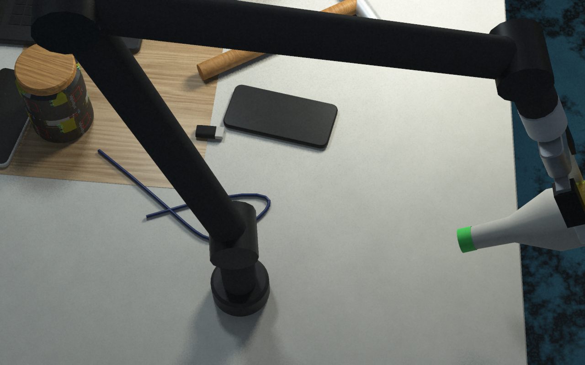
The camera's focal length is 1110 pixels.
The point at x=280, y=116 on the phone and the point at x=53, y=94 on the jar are 0.32 meters apart.
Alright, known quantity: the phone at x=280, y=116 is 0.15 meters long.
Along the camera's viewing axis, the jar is 1.45 meters out.
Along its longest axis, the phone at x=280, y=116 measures 0.15 meters.
